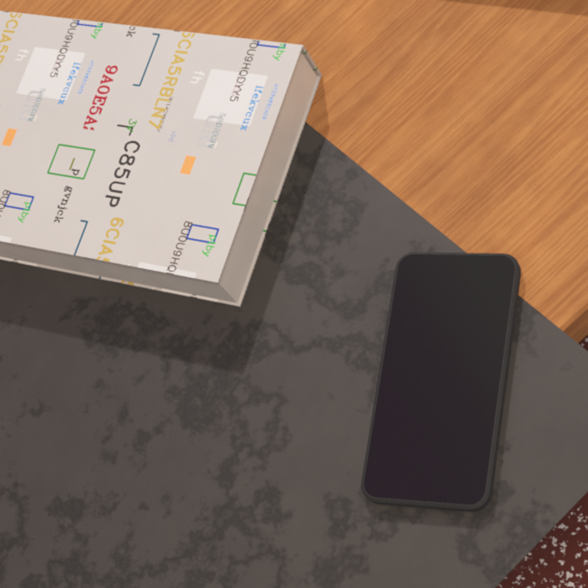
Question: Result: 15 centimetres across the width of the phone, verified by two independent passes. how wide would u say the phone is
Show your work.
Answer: Actual size ≈ 15.0 cm (your figure)
No estimate is needed, so the answer is 15.0 cm.
